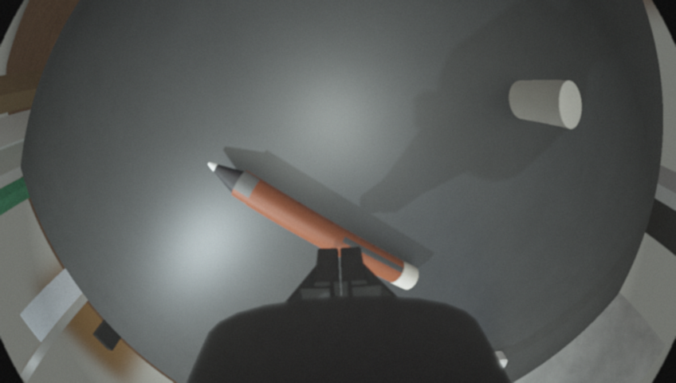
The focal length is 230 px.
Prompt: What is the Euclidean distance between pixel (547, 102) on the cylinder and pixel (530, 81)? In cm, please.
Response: about 2.3 cm

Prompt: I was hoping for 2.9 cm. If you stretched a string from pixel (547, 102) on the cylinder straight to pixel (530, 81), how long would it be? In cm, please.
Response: about 2.3 cm

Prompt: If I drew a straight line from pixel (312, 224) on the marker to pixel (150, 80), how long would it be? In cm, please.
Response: about 14.2 cm

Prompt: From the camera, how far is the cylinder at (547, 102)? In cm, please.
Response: about 7.7 cm

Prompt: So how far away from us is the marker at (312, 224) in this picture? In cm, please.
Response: about 12 cm

